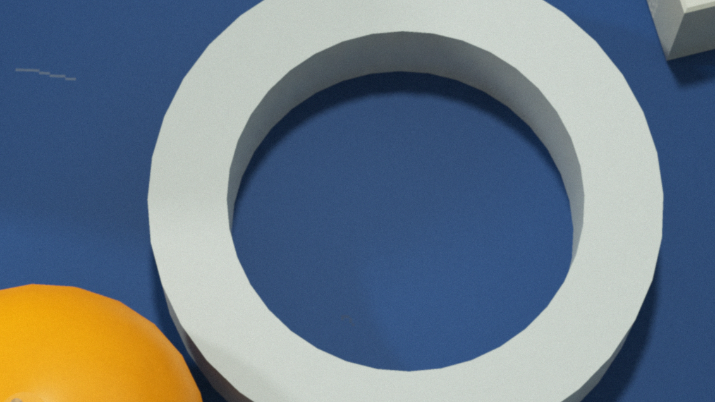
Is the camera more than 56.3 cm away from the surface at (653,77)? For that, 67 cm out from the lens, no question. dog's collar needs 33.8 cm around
Yes.
